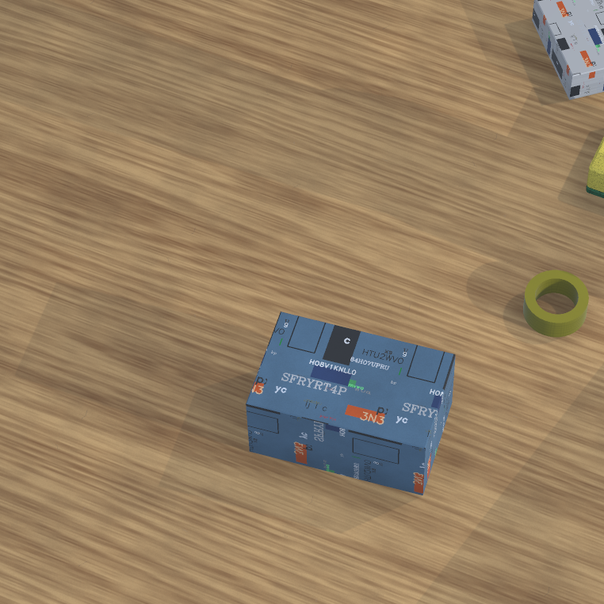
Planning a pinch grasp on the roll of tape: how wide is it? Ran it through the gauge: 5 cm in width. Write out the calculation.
Physical span ~ 5.0 cm, as given
So the width is 5.0 cm.
